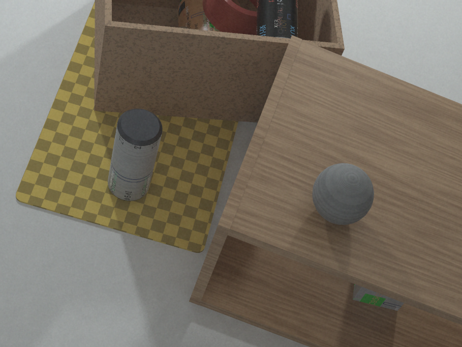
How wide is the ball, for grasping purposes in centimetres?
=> 6.5cm
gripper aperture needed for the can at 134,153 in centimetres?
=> 5.1cm
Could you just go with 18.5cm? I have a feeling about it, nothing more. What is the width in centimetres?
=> 5.1cm
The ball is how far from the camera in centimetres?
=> 98.5cm
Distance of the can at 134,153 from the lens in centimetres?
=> 110.9cm
